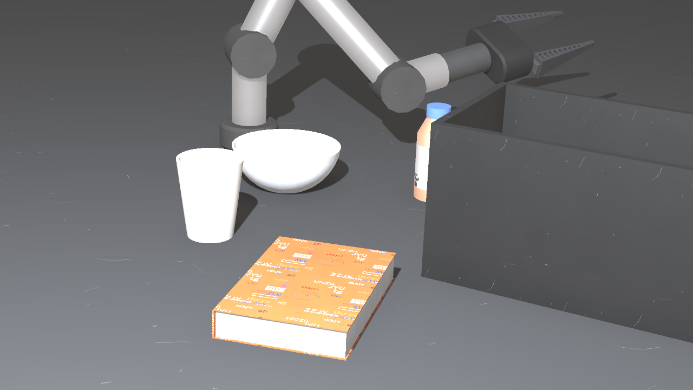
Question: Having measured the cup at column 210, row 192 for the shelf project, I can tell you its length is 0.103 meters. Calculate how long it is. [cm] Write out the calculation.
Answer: Physical size = 10.3 cm (from the question)
There's nothing to calculate: the length is 10.3 cm.
